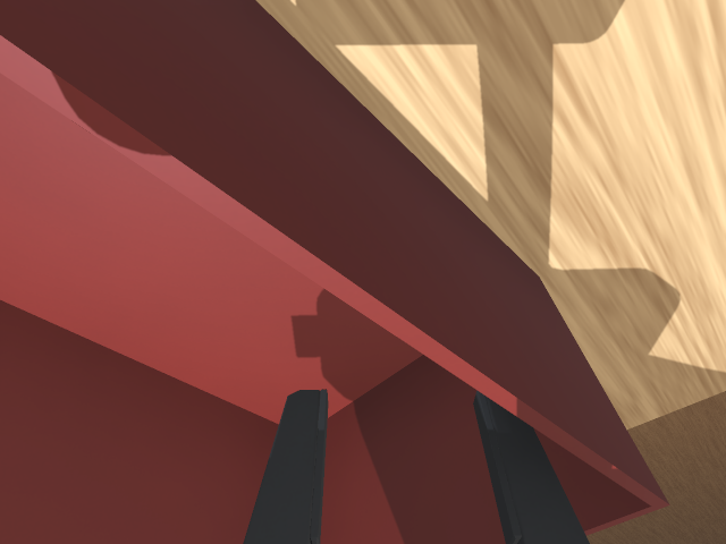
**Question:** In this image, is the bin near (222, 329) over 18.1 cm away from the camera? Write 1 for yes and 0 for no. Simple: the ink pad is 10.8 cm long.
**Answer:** 0

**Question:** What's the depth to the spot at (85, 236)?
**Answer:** 13 cm

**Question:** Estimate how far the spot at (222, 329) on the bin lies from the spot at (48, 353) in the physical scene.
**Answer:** 5.4 cm

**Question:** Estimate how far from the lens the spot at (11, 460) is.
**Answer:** 12.1 cm

